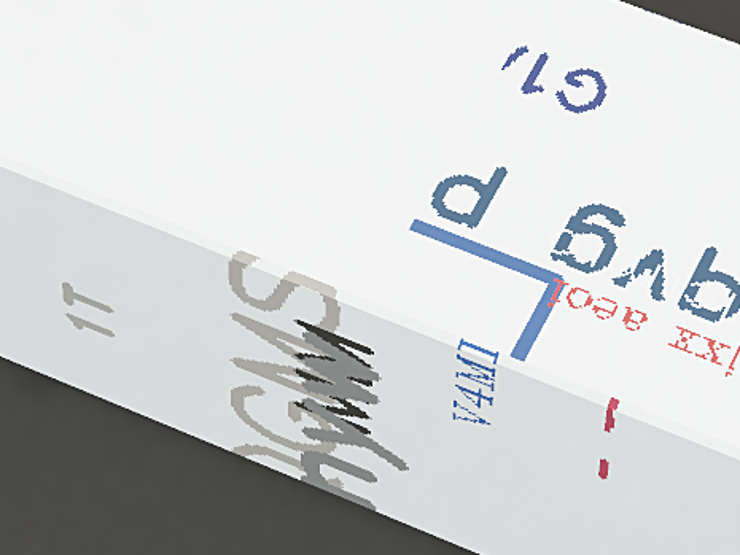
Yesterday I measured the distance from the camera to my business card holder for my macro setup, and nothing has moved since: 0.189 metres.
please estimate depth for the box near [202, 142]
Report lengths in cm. 37.2 centimetres
